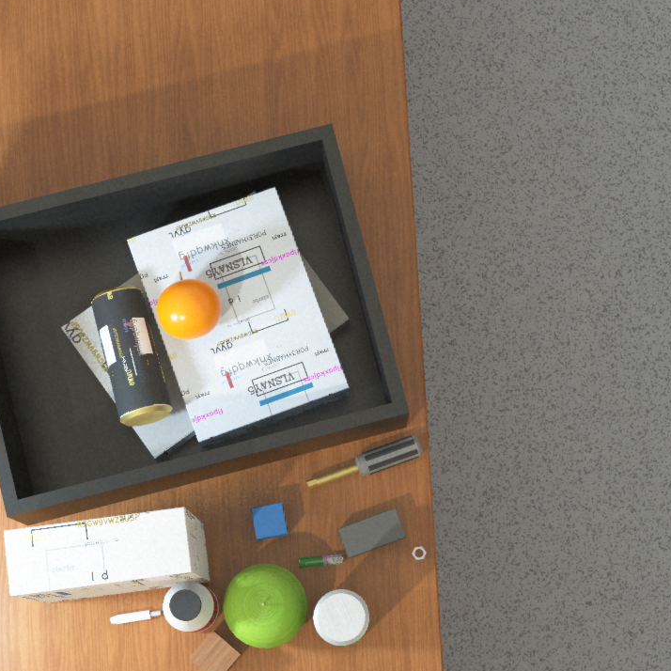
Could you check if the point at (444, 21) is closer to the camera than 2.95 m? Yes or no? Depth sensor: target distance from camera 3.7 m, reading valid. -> no
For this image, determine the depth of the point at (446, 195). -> roughly 3.64 m
